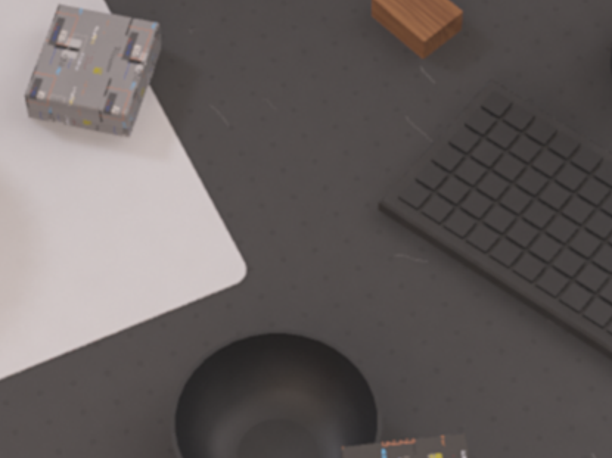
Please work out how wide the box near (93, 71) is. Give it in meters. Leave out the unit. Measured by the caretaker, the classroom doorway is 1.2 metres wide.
0.08
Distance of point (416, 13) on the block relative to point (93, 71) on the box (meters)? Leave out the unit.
0.23
